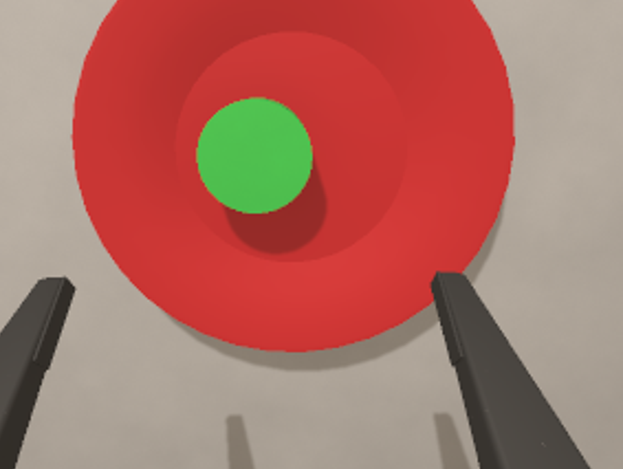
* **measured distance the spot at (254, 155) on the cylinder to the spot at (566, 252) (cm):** 17.8
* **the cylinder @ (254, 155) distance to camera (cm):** 18
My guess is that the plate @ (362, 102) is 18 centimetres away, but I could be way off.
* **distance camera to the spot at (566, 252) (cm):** 23.8
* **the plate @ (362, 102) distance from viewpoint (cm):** 19.8
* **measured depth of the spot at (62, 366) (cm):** 24.3
